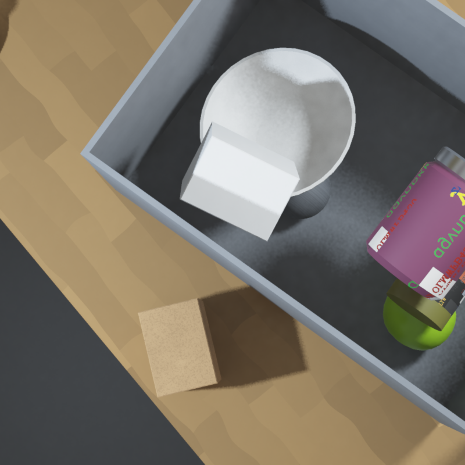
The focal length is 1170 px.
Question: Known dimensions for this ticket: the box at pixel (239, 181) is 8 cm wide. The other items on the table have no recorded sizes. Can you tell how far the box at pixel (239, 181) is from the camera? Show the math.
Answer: Actual size = 8.0 cm (your figure)
Edges: (193, 158), (285, 205)
Apparent size = √((285 - 193)² + (205 - 158)²) = 103 px
Distance from the camera = focal length × actual size / apparent size = 1170 × 8.0 / 103 = 90.9 cm
